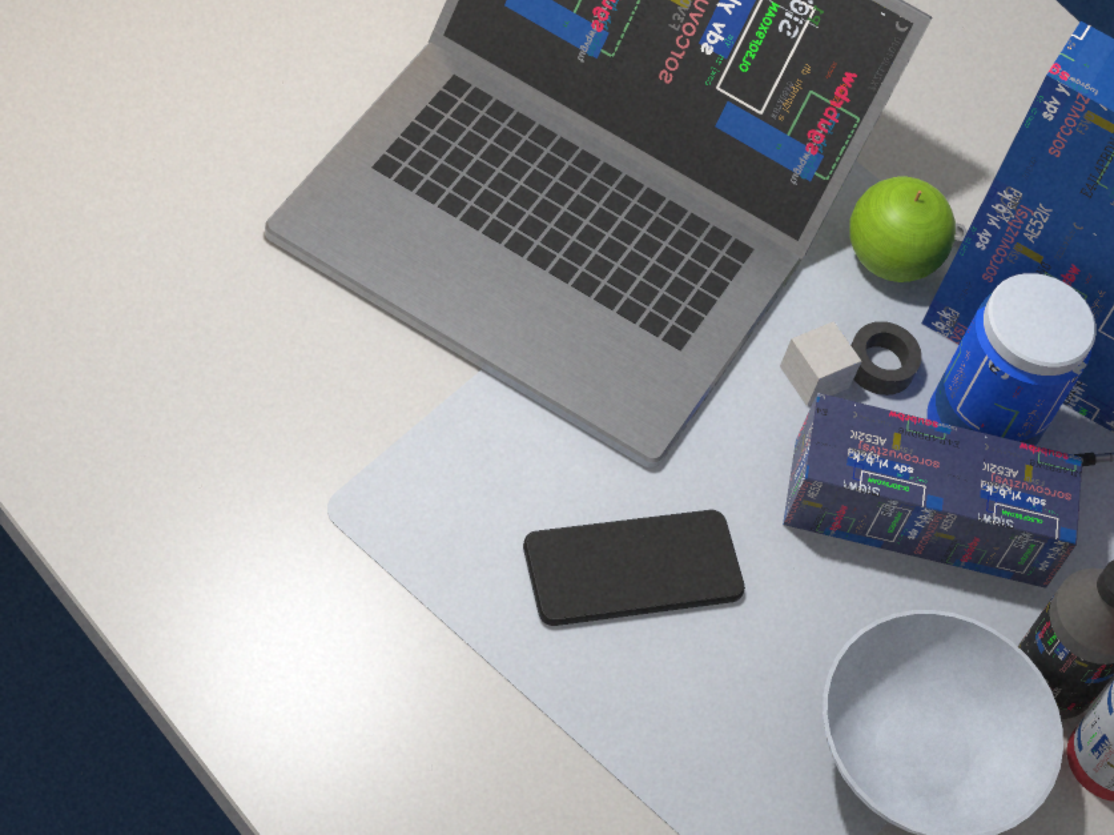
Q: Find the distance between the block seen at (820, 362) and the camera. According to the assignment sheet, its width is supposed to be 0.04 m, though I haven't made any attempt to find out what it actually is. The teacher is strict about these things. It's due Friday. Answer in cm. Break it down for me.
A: True span ~ 4.9 cm
Endpoints: (791, 383), (848, 344)
Span in the image = sqrt((848 - 791)**2 + (383 - 344)**2) = 69 px
Focal length ~ 2360 px
Distance from the camera = focal length * true span / span in the image = 2360 * 4.9 / 69 = 167.6 cm
